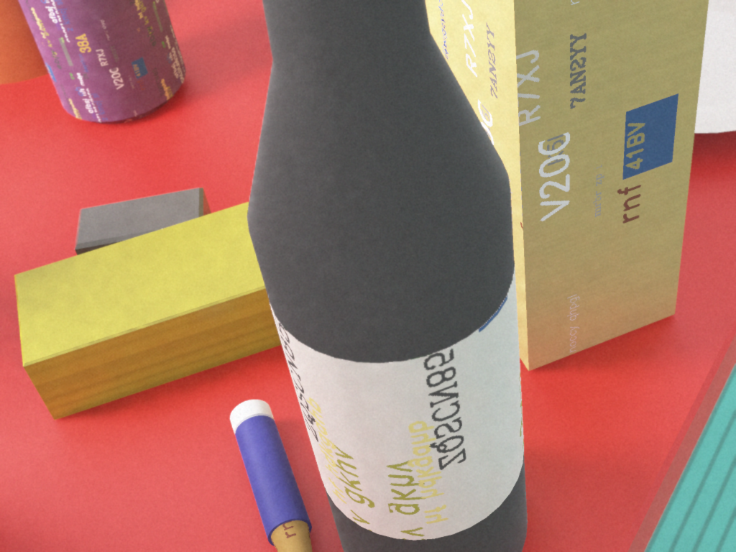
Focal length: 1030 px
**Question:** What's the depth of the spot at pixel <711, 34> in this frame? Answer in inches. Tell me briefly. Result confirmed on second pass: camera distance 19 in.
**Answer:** 19 in, going by the figure you gave.

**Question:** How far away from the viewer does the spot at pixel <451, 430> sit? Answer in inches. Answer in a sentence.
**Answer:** That's 9.6 in.

